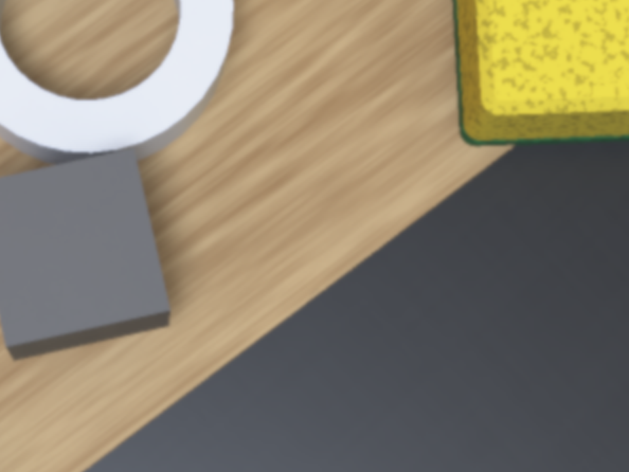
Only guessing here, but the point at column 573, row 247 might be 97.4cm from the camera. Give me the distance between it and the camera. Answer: Approx. 49.3cm
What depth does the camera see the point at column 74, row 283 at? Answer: Approx. 45.6cm
